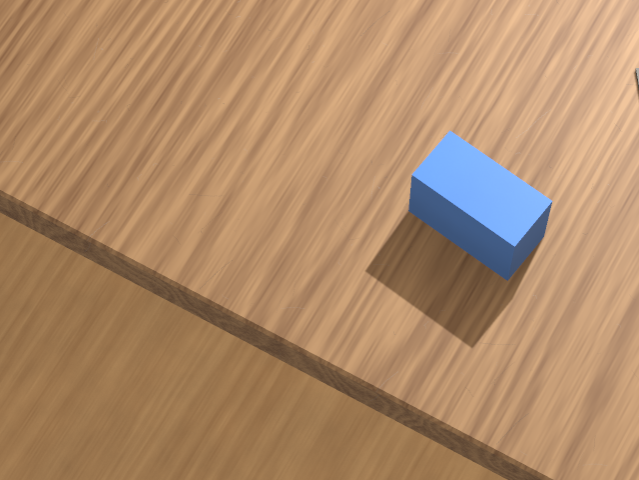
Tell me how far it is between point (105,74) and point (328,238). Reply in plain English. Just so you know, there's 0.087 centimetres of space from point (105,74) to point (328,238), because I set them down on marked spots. It looks closer to 15.7 centimetres, so I'd double-check that 0.087 centimetres.
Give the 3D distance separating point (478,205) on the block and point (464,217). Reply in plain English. Approximately 1 centimetre.
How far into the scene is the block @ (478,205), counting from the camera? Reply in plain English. I'd say 104 centimetres.
